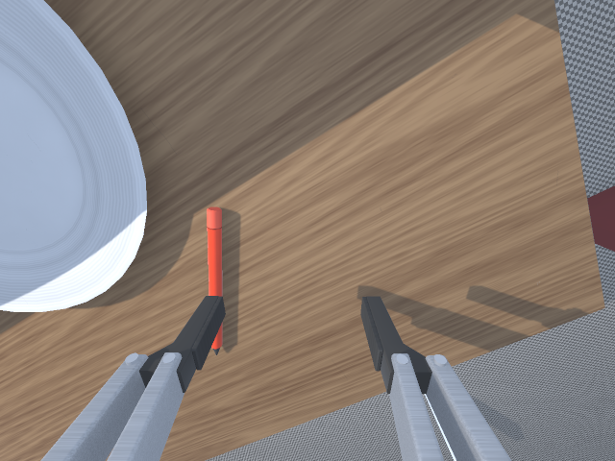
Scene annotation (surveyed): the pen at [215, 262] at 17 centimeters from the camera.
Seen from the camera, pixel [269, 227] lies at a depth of 17 centimeters.
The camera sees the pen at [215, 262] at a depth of 17 centimeters.
